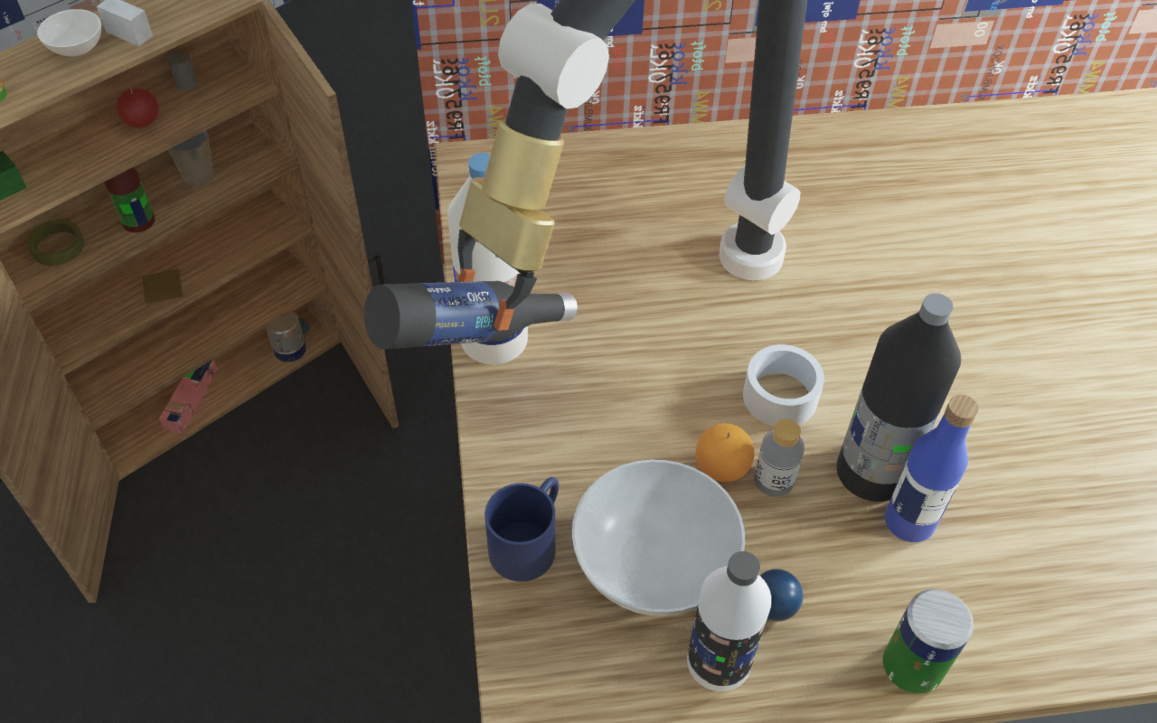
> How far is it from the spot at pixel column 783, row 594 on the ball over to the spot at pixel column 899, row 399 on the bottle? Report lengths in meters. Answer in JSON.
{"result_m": 0.24}
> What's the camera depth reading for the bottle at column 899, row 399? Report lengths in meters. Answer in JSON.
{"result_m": 1.24}
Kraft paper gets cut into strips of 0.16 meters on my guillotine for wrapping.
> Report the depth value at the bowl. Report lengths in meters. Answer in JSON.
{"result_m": 1.36}
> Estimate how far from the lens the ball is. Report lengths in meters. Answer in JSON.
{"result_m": 1.27}
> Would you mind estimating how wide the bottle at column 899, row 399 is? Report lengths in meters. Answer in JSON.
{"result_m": 0.08}
